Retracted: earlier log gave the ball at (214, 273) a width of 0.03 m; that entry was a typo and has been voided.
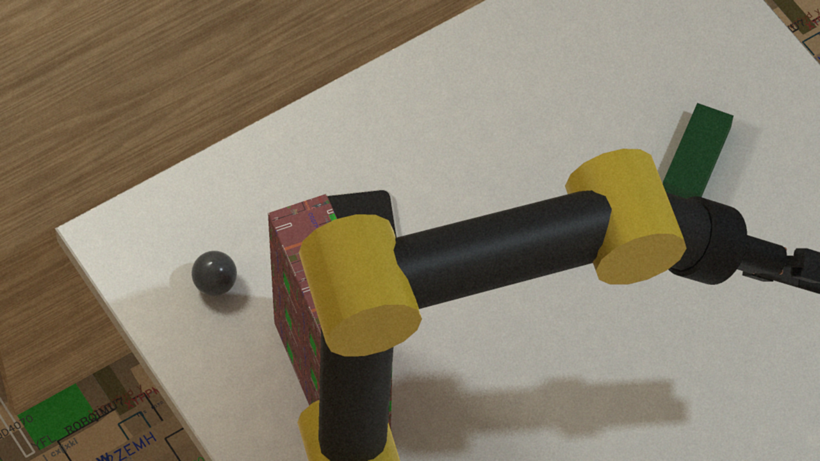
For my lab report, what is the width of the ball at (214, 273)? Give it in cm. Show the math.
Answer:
Depth ≈ 265.7 cm
Edge pixels: (191, 273), (236, 273)
Span in pixels = 236 − 191 = 45 px
Focal length ≈ 2690 px
Real span = depth × span in pixels / focal length = 265.7 × 45 / 2690 = 4.4 cm
